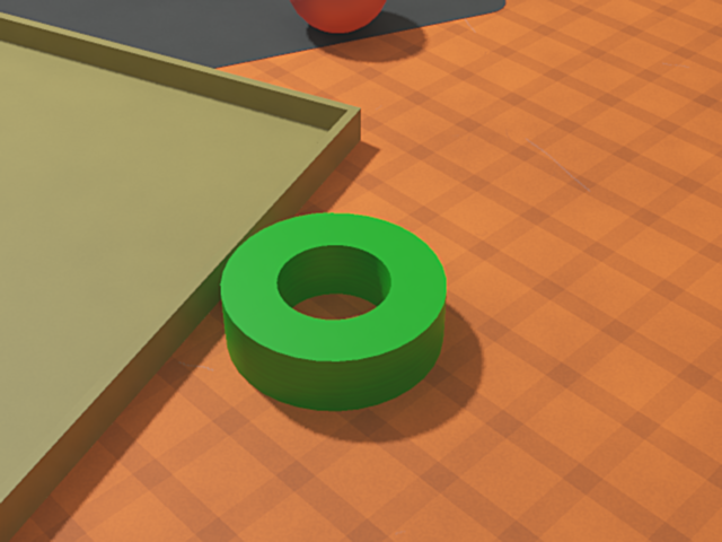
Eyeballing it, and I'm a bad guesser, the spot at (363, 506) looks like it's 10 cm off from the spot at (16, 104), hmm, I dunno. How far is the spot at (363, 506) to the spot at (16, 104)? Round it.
22 cm
